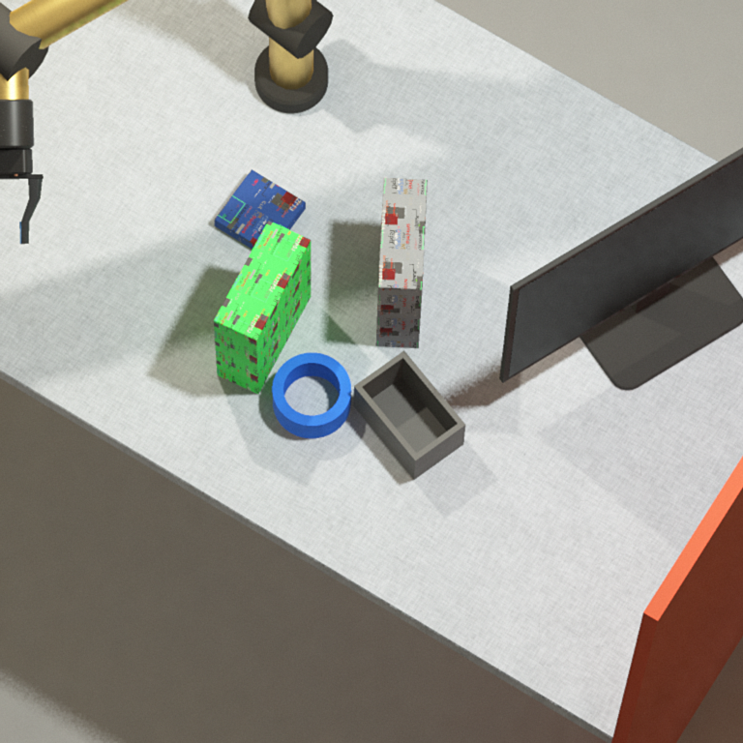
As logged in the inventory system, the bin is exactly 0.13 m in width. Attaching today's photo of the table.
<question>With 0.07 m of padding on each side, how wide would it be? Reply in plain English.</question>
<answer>Going by the figure you gave, it's 0.27 m.</answer>
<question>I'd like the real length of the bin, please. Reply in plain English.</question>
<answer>0.2 m.</answer>
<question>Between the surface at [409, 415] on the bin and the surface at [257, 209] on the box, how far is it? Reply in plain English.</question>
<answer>0.48 m</answer>
